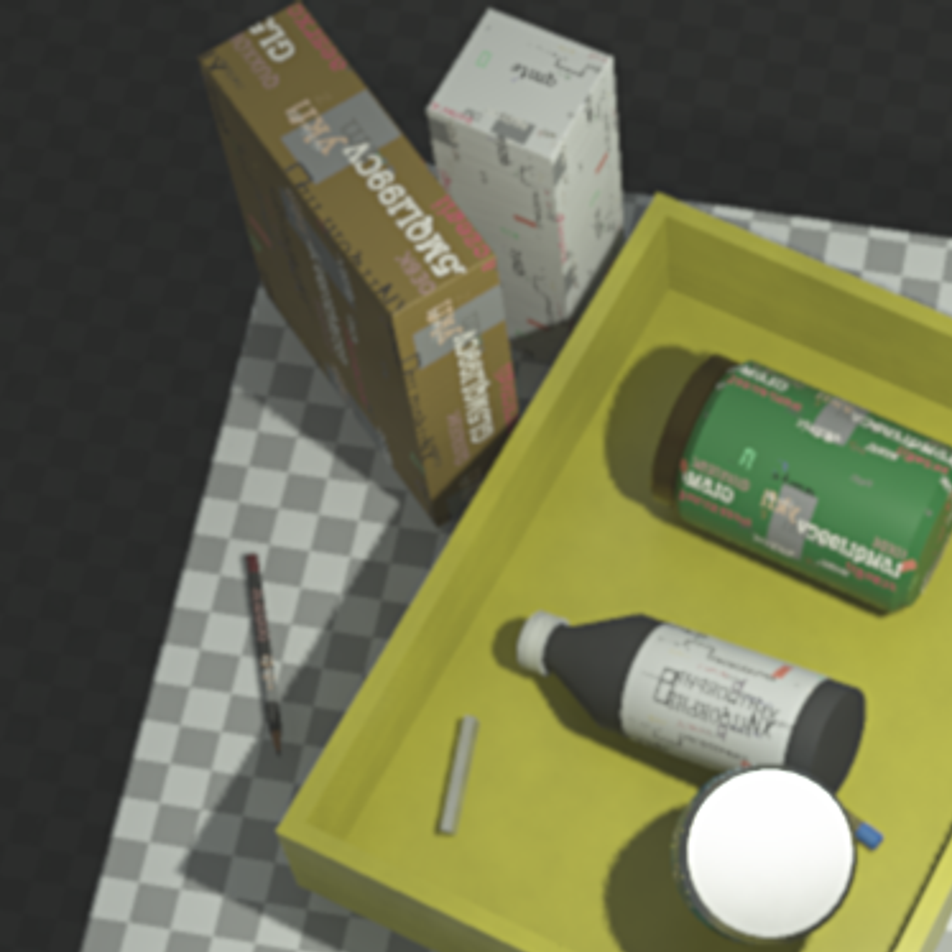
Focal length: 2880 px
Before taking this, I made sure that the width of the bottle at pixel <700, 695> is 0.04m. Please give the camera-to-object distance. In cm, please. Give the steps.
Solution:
Physical span = 4.0 cm (as stated)
Endpoints: (670, 751), (708, 637)
Apparent span = sqrt((708 - 670)^2 + (751 - 637)^2) = 120 px
Distance from the camera = focal length * physical span / apparent span = 2880 * 4.0 / 120 = 96.0 cm
